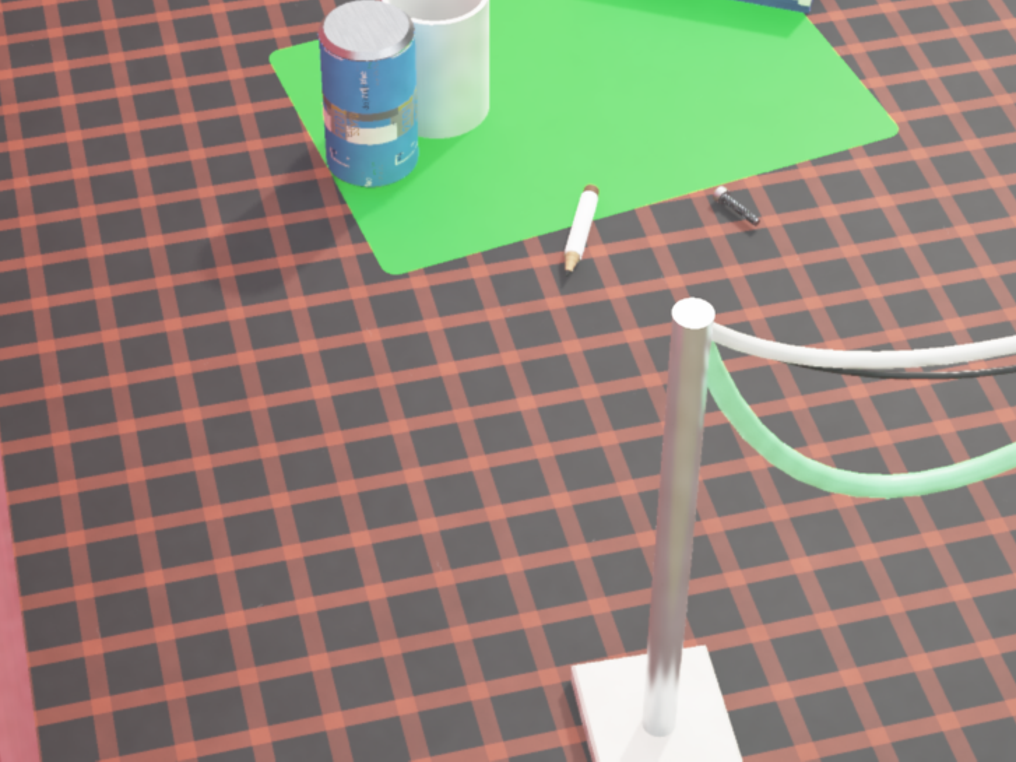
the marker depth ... 1.6 m
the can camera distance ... 1.6 m
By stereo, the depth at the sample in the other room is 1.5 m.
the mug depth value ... 1.6 m
